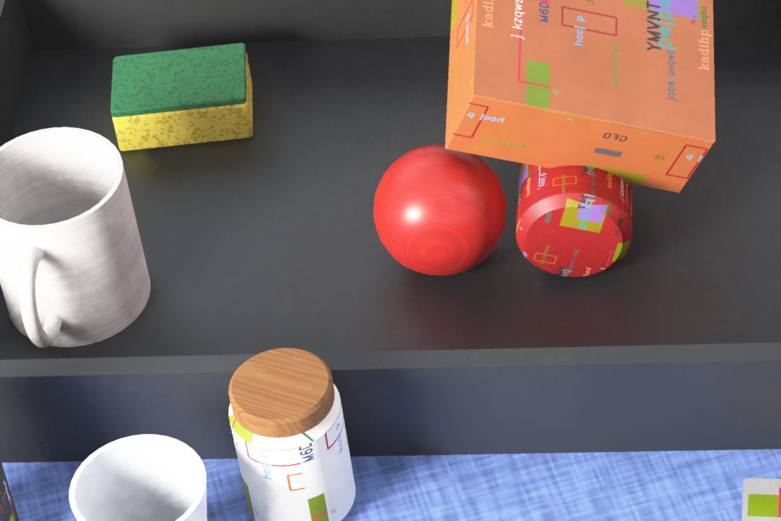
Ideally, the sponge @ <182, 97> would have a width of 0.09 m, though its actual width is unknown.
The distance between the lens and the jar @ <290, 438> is 1.42 m.
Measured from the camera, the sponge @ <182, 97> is 1.71 m away.
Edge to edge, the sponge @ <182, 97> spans 0.07 m.
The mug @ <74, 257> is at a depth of 1.56 m.
